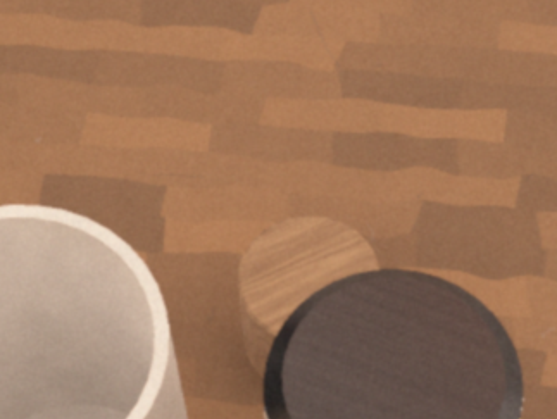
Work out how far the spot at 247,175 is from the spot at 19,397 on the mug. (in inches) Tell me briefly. About 4 inches.
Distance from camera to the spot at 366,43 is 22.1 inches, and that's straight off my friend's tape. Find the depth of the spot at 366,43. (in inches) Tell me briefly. The answer is 22.1 inches.
